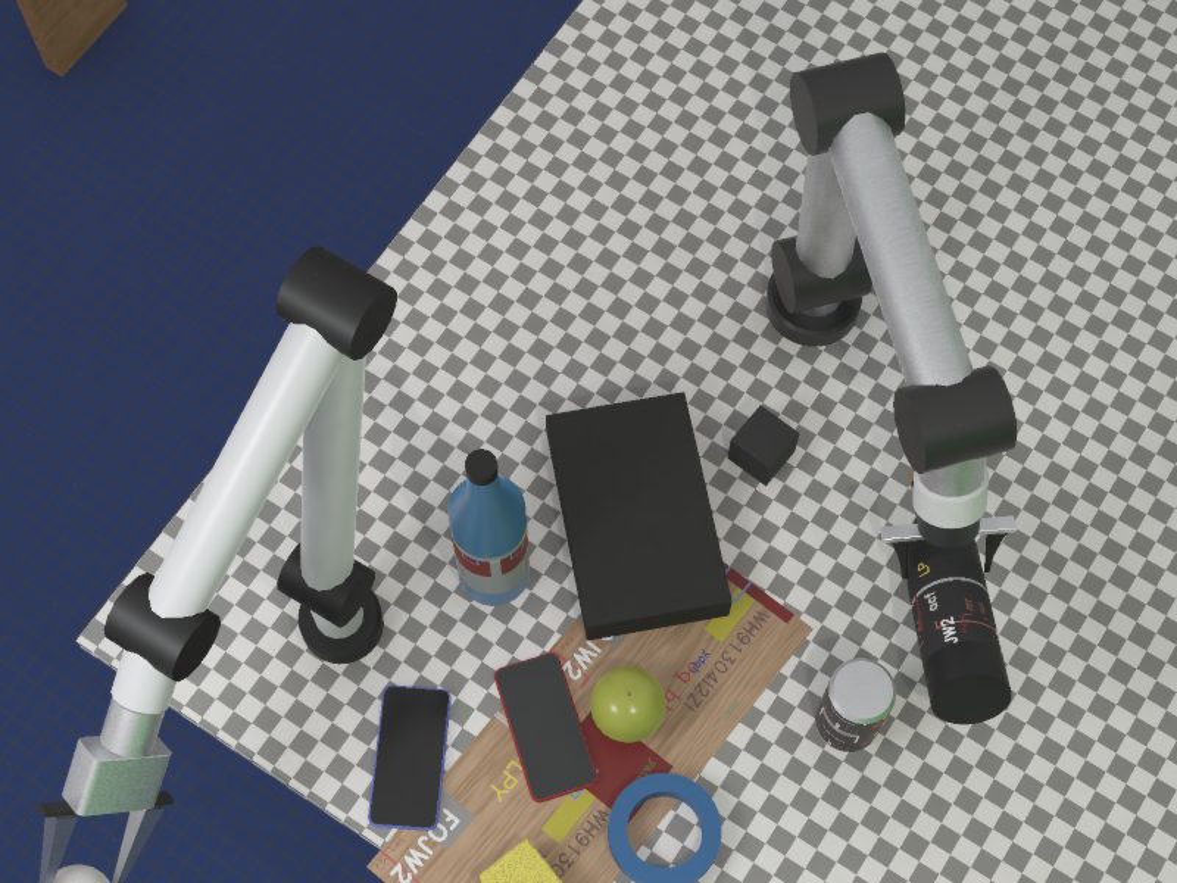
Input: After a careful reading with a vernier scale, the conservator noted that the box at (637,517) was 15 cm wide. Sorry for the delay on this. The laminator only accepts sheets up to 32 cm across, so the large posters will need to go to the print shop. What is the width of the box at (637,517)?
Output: 15 cm.
